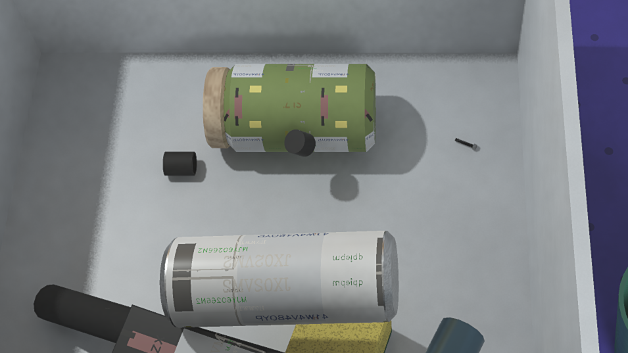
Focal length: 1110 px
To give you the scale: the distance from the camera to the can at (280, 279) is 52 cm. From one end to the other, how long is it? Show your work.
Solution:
Depth = 52.0 cm, as given
Opposite edges: (159, 282), (398, 276)
Apparent size = √((398 − 159)² + (282 − 276)²) = 239 px
Physical size = depth × apparent size / focal length = 52.0 × 239 / 1110 = 11.2 cm
